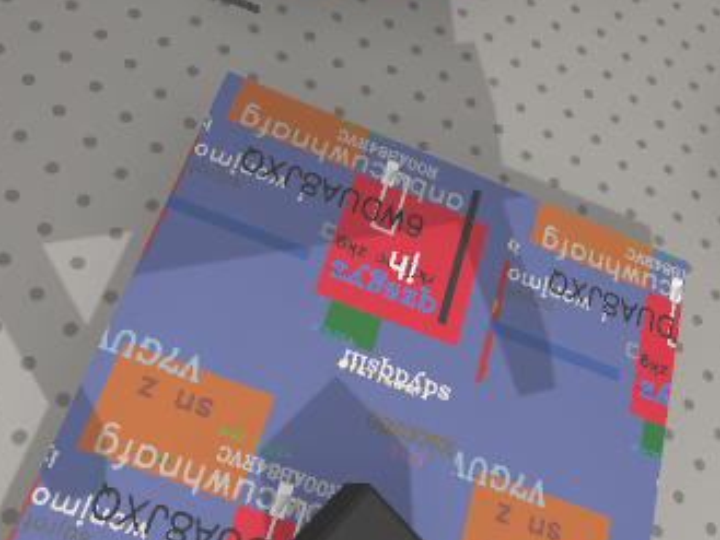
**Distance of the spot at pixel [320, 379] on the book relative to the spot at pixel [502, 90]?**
13.8 cm

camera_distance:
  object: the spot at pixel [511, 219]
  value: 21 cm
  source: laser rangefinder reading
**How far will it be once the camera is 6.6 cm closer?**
14.4 cm

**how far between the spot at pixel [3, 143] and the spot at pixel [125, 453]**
10.7 cm

